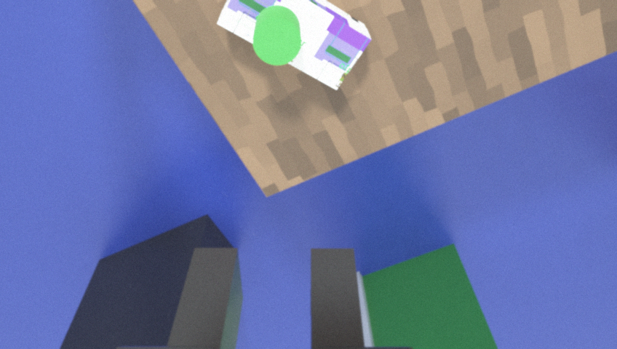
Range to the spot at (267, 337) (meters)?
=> 2.171
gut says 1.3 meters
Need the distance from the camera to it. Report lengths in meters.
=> 2.171
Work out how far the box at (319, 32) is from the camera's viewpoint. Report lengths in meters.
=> 0.447
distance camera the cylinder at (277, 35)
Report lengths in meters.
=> 0.41
